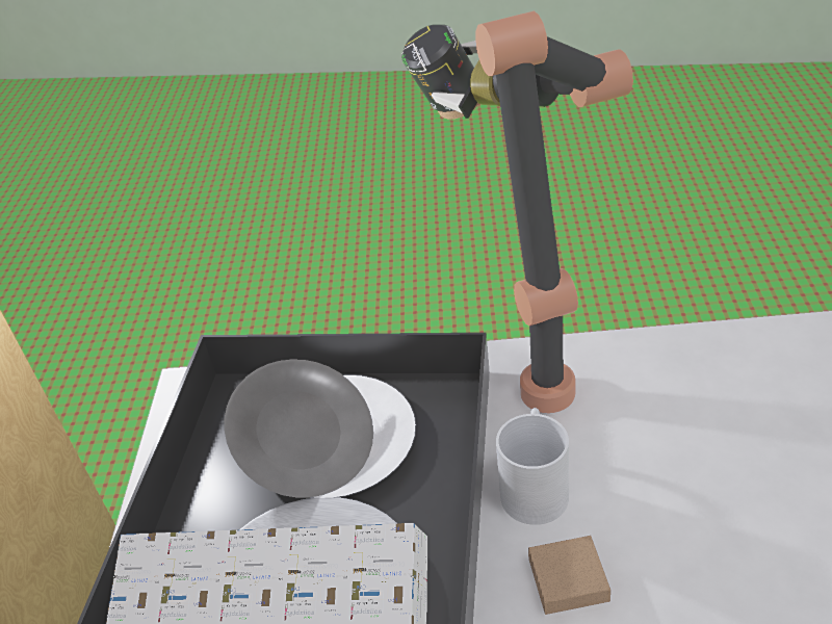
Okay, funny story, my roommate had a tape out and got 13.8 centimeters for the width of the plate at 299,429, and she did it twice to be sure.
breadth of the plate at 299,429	13.8 centimeters.
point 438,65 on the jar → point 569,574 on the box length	48.2 centimeters.
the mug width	5.8 centimeters.
